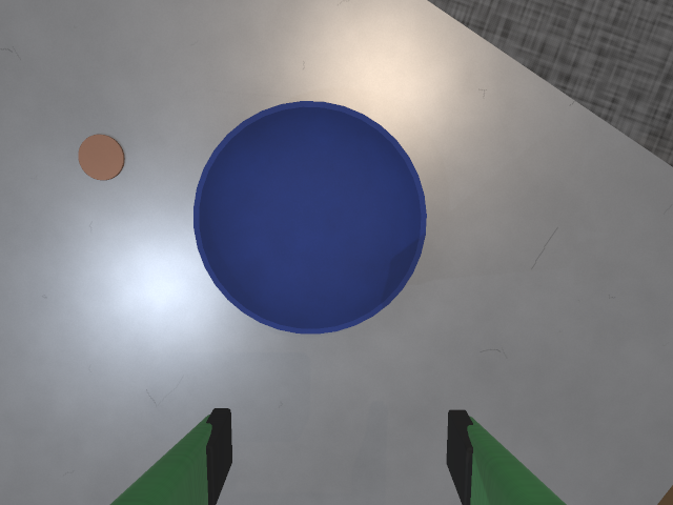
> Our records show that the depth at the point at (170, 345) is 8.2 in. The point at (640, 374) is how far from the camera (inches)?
It's 8.3 in away.
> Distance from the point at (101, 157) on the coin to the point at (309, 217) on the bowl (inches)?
3.5 in
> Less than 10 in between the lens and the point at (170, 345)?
yes
